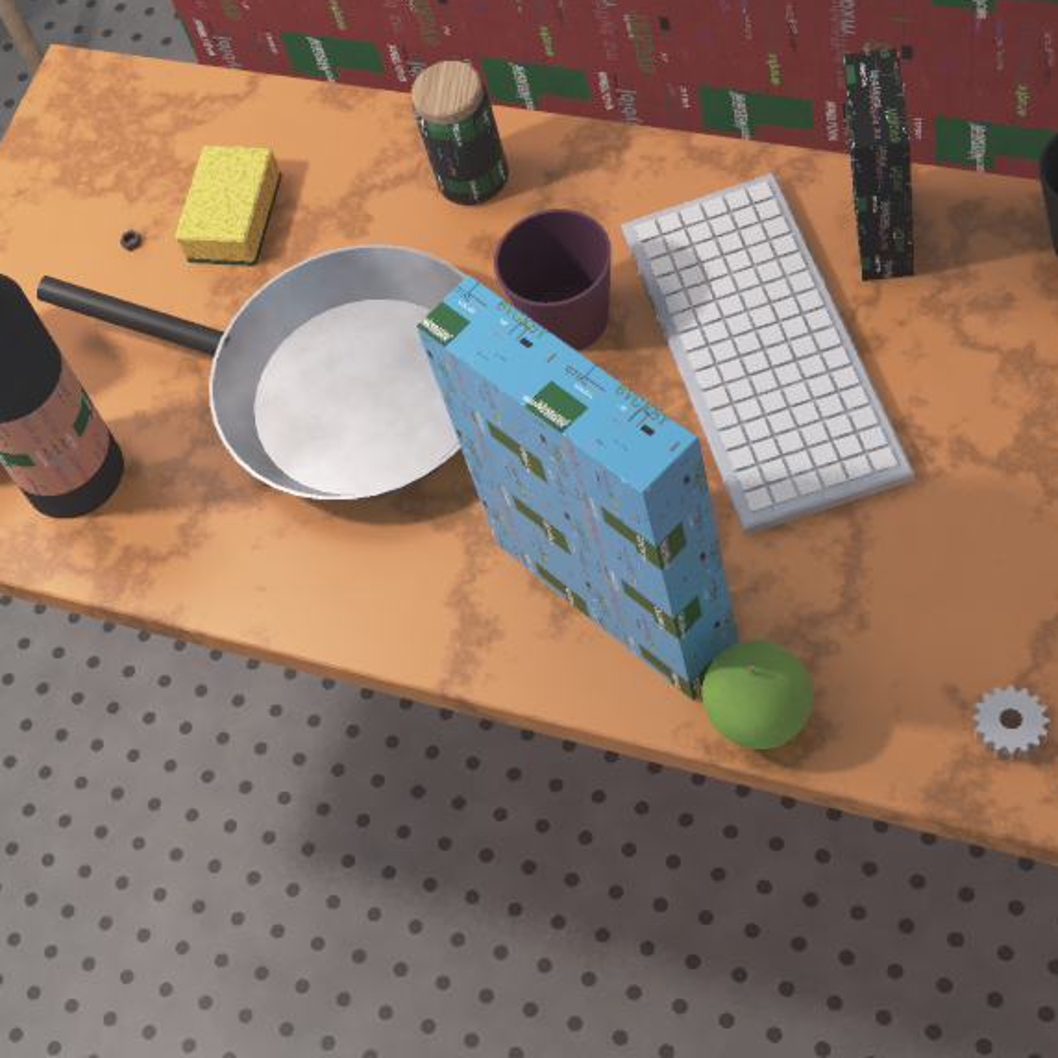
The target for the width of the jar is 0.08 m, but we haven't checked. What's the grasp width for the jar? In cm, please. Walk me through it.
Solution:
Depth ≈ 180.7 cm
Opposite edges: (424, 144), (494, 121)
Span in the image = sqrt((494 - 424)^2 + (144 - 121)^2) = 74 px
Focal length ≈ 2220 px
True span = depth * span in the image / focal length = 180.7 * 74 / 2220 = 6.0 cm
